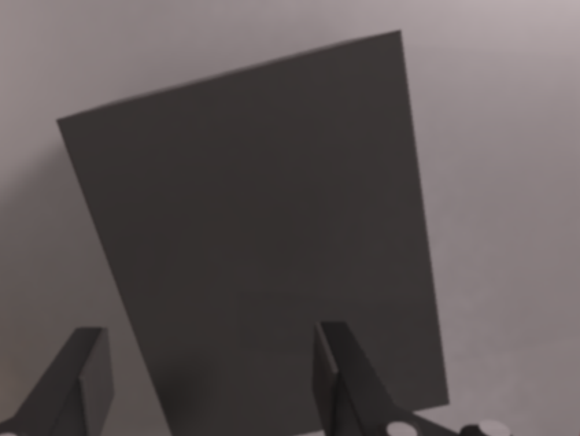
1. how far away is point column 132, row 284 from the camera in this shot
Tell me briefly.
Point column 132, row 284 is at a depth of 0.143 m.
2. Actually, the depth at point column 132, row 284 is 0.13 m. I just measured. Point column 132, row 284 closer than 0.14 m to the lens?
Yes
